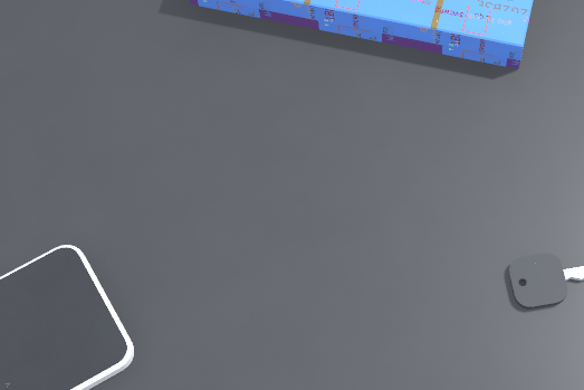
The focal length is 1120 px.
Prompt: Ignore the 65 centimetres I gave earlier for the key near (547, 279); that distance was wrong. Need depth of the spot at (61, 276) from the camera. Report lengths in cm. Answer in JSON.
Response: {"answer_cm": 55.5}

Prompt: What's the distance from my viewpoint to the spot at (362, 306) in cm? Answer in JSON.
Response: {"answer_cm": 54.4}

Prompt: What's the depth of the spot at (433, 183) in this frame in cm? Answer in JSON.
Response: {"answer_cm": 56.8}

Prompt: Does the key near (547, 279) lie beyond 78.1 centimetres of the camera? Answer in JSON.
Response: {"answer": false}

